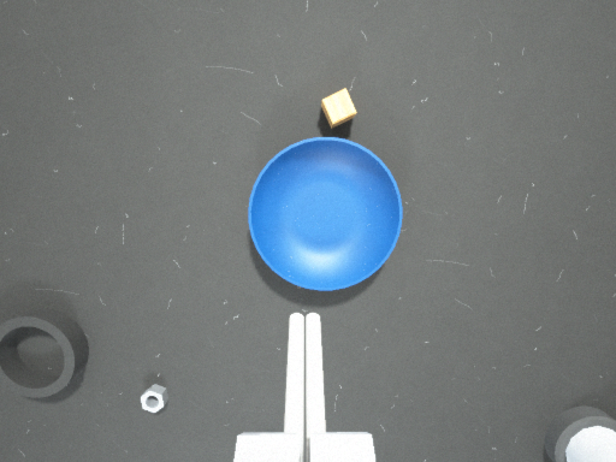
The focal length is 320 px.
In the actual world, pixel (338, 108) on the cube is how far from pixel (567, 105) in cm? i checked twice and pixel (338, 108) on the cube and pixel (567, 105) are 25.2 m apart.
It looks closer to 25.2 cm, so I'd double-check that 25.2 m.

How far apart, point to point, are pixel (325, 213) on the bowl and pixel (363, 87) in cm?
14.2 cm

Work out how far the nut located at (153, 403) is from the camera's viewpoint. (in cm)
39.1 cm

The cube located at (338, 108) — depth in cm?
32.3 cm

